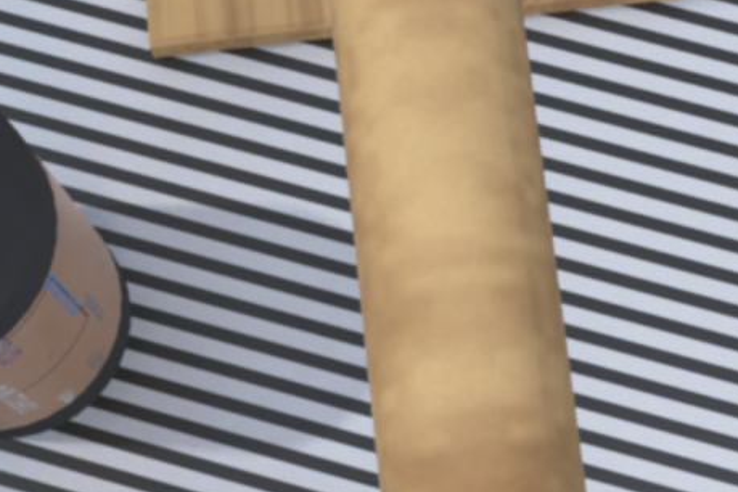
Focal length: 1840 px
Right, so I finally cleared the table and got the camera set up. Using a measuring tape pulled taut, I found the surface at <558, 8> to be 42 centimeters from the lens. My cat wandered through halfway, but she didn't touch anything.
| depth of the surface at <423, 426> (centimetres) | 14.1 |
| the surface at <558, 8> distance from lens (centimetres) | 42 |
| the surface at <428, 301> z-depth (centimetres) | 14.3 |
